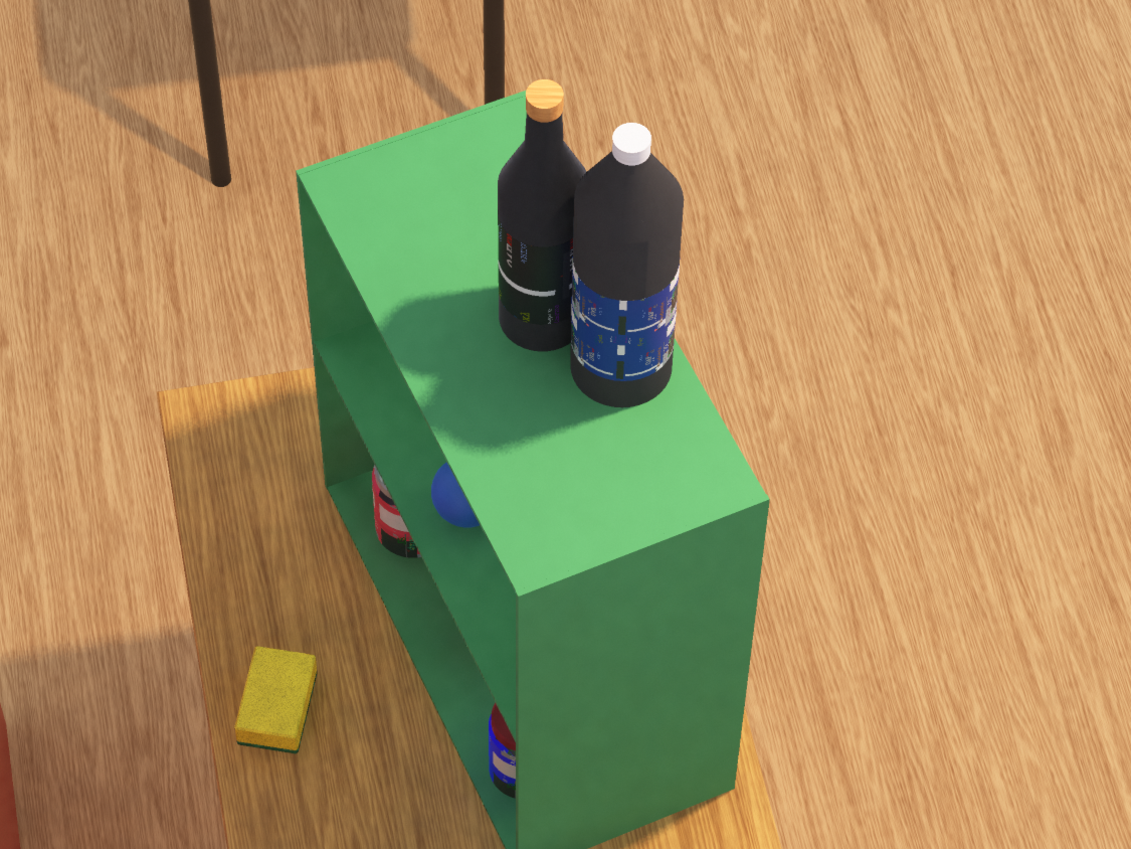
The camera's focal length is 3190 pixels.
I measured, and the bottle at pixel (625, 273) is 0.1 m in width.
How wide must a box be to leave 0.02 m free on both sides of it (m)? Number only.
0.14
